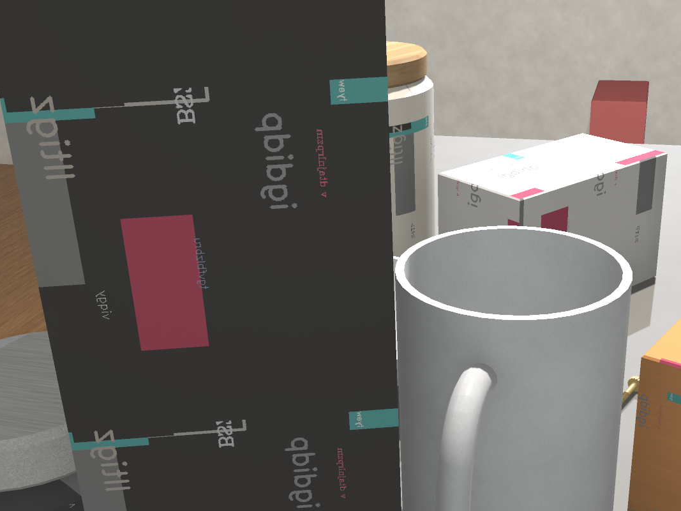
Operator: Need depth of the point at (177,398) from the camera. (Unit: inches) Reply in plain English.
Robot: It's roughly 5.7 inches from the lens.
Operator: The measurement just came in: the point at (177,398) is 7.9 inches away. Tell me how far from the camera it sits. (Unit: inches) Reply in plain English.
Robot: 7.9 inches from the camera.
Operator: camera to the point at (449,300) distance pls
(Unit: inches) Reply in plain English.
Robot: 18 inches.
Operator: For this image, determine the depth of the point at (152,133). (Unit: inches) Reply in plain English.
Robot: Depth: 7 inches.
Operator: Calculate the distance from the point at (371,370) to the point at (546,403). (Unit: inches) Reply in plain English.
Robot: Straight line: 7.5 inches.
